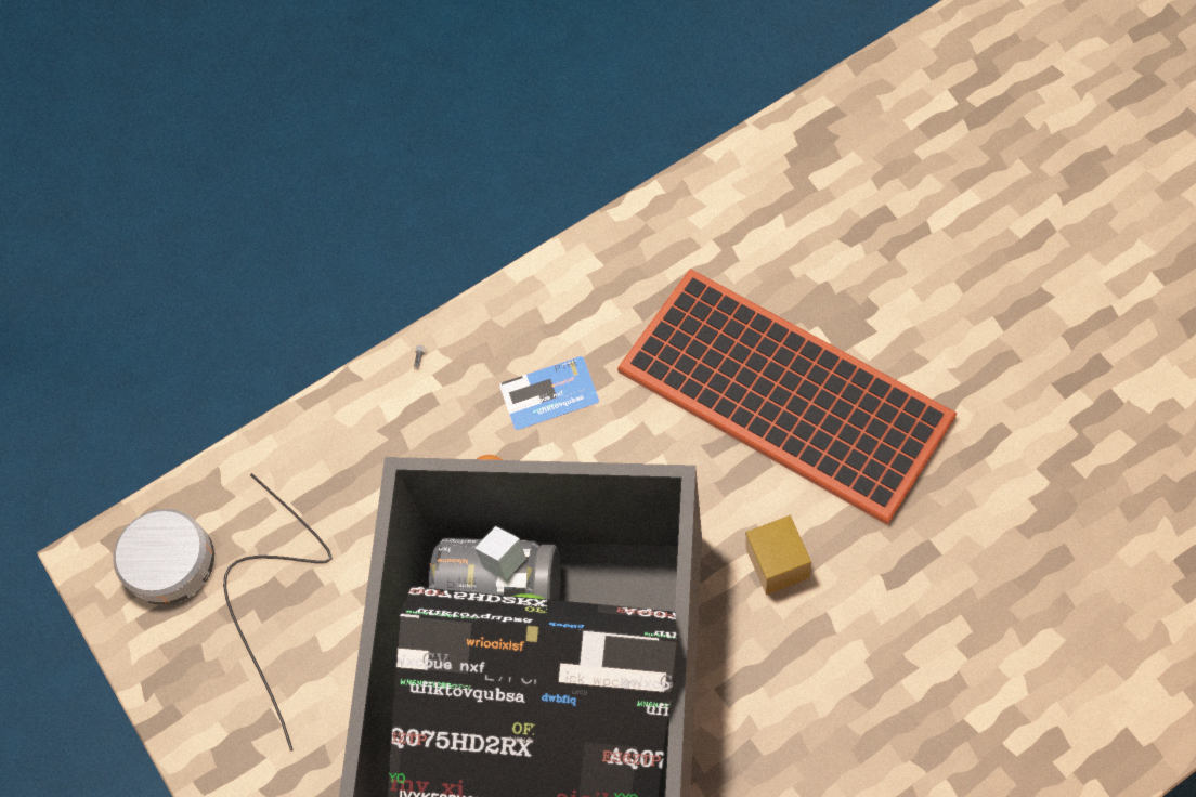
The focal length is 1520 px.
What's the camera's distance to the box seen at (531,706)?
115.8 centimeters
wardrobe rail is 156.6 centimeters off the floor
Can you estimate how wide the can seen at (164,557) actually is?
9 centimeters
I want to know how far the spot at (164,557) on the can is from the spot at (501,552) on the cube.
33.2 centimeters
